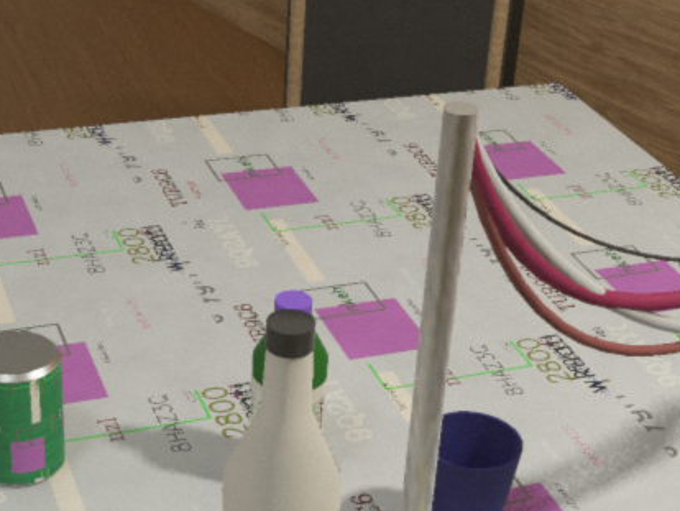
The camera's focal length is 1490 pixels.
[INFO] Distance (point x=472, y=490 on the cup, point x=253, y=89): 130.4 in
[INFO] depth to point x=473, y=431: 46.8 in
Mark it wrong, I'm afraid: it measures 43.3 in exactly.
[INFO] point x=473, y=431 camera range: 43.3 in
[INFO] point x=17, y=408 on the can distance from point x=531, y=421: 16.9 in
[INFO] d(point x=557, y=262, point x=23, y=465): 18.2 in
